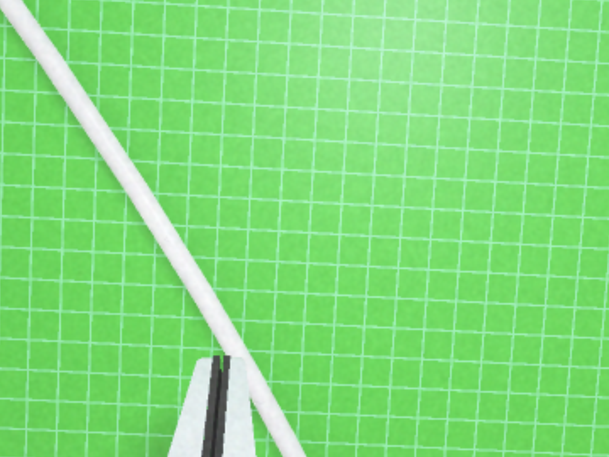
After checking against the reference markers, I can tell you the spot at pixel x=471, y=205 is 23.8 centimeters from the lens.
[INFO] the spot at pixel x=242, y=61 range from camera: 23.1 centimeters.
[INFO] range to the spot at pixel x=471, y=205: 23.8 centimeters.
